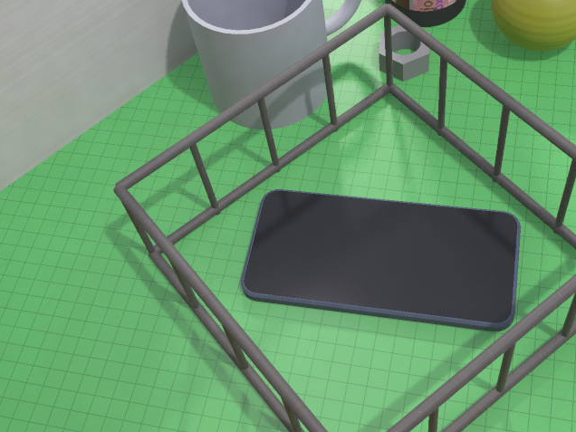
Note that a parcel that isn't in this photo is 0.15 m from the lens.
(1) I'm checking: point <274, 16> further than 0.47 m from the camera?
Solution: Yes.
